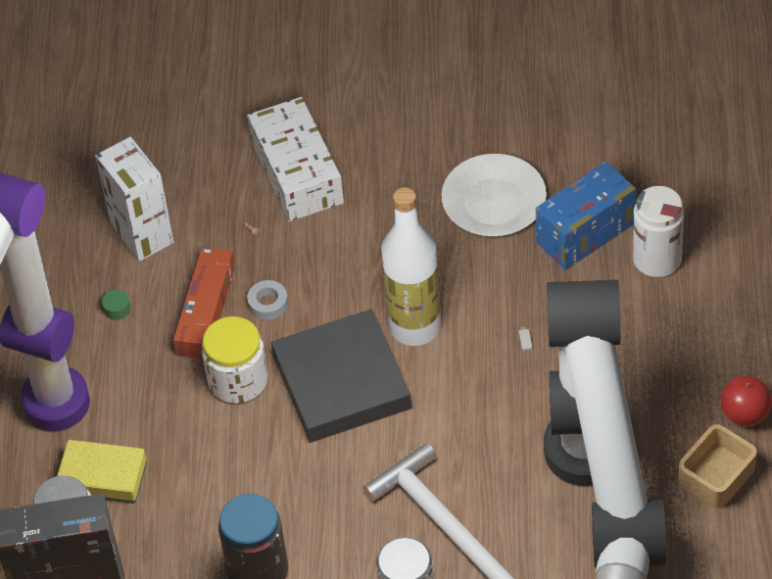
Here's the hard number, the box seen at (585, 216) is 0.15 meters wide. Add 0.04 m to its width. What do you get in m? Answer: 0.19 m
